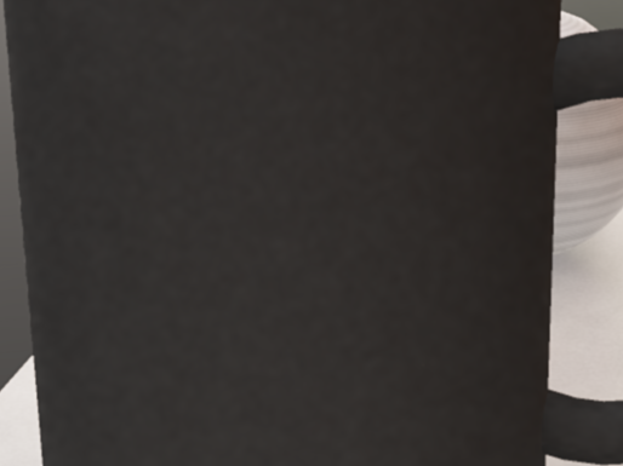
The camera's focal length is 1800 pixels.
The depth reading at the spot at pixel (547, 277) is 27 cm.
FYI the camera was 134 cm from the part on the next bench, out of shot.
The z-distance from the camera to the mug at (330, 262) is 24 cm.
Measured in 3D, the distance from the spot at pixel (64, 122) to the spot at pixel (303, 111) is 3 cm.
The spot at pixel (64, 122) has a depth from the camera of 24 cm.
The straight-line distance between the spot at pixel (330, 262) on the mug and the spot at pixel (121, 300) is 3 cm.
